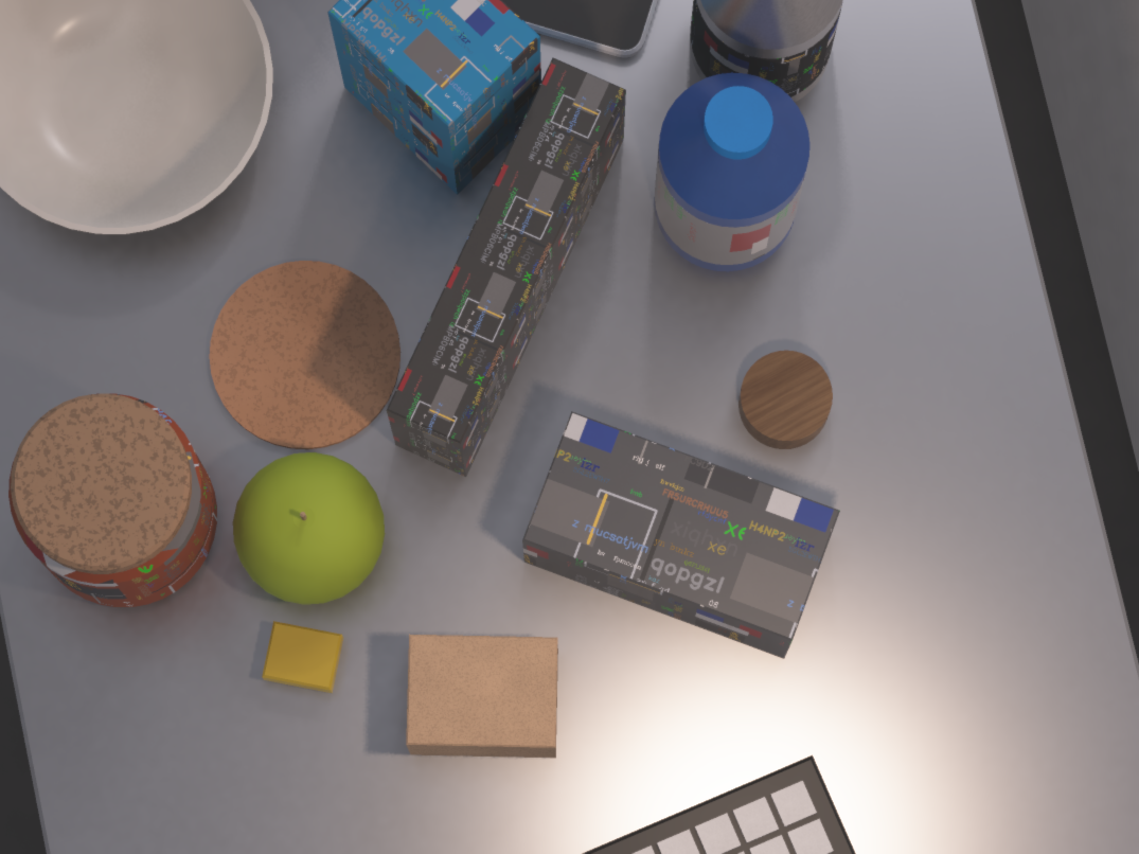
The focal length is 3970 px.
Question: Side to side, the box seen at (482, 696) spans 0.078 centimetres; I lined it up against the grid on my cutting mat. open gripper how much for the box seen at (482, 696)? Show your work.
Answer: 0.078 centimetres can't be right, so I'll go by the picture.
Distance from the camera ≈ 180.3 cm
Opposite edges: (408, 694), (556, 697)
Apparent size = √((556 − 408)² + (697 − 694)²) = 148 px
True size = distance from the camera × apparent size ÷ focal length = 180.3 × 148 ÷ 3970 = 6.7 cm
